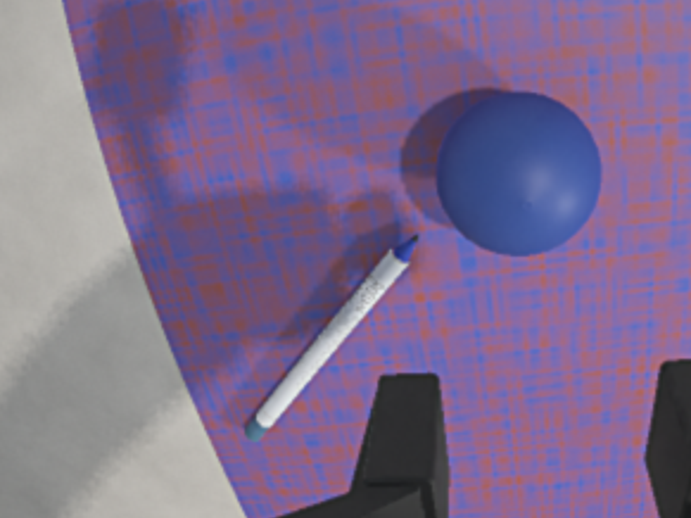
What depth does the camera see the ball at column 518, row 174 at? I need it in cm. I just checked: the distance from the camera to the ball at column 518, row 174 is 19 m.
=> About 19.3 cm, going by the photo. Is 19 m a typo?
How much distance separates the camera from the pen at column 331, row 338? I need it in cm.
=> 28.5 cm
